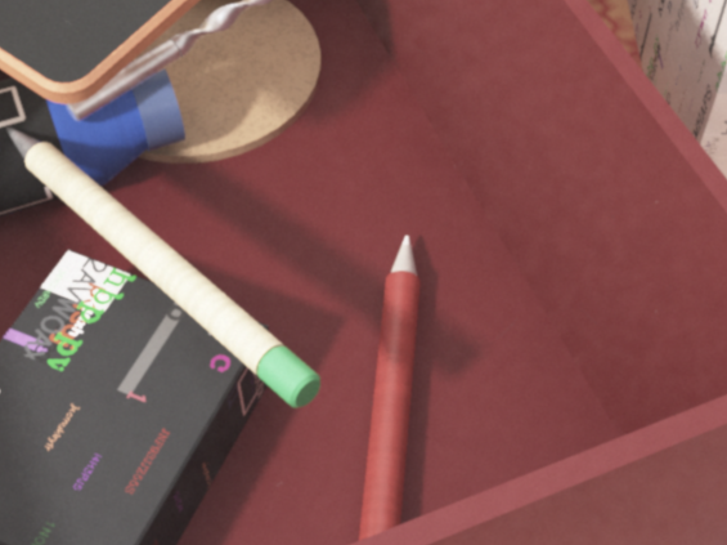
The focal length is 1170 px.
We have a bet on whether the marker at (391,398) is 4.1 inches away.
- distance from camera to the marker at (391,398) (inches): 13.7
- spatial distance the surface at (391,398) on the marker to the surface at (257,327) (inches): 2.3
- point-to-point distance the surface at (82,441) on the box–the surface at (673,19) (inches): 9.5
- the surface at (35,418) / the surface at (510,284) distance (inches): 6.2
